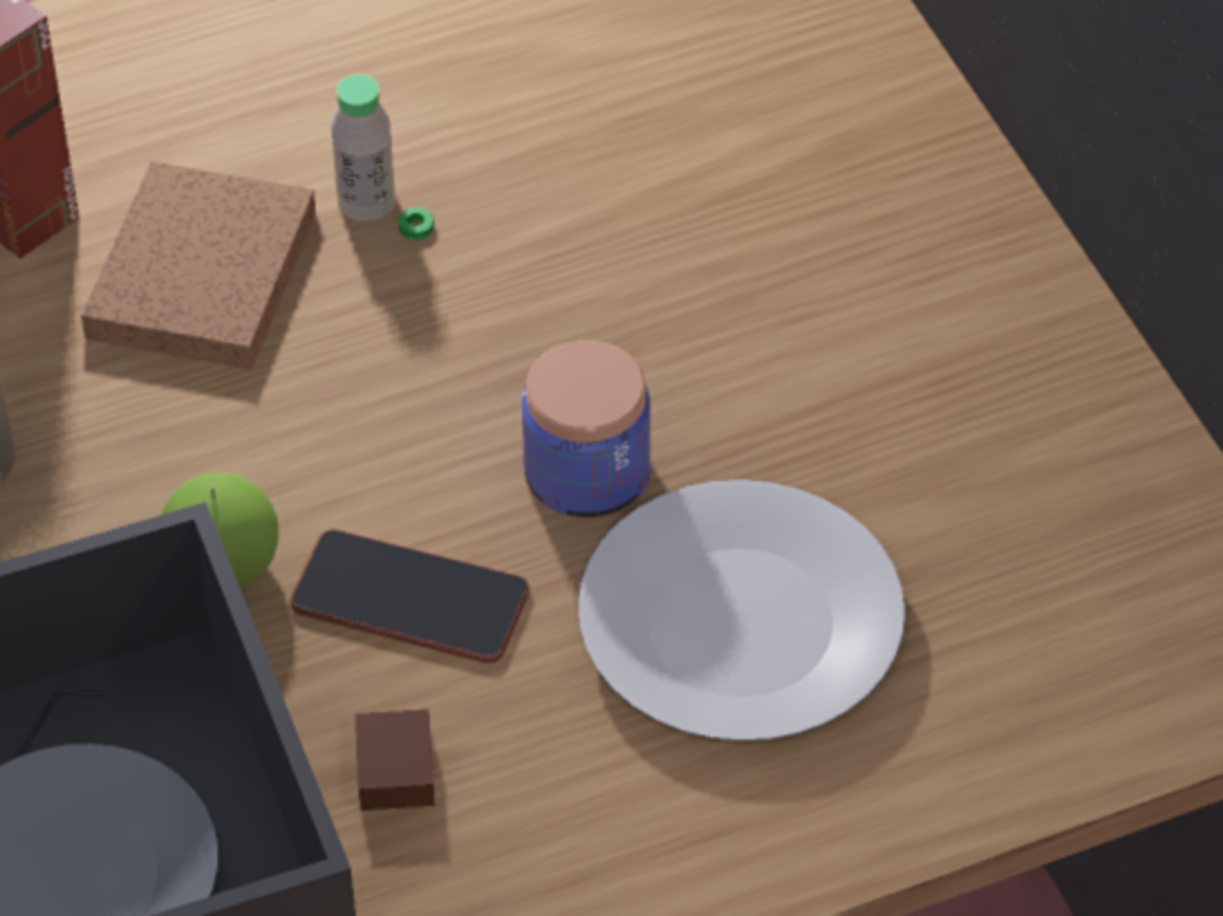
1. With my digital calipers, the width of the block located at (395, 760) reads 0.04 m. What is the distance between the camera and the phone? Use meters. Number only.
2.16
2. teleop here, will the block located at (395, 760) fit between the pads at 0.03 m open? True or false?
false
